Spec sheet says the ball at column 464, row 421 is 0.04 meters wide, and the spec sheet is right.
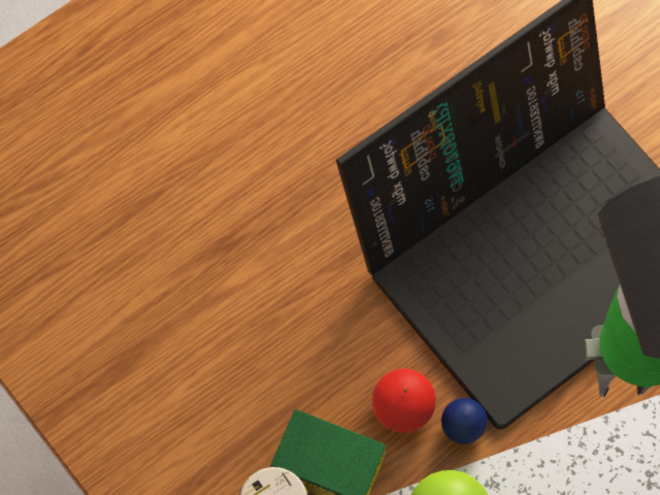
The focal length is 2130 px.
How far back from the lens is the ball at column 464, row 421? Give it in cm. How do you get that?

True span ≈ 4.0 cm (your figure)
Endpoints: (441, 421), (486, 421)
Span in pixels = 486 - 441 = 45 px
Distance from the camera = focal length · true span / span in pixels = 2130 · 4.0 / 45 = 189.3 cm
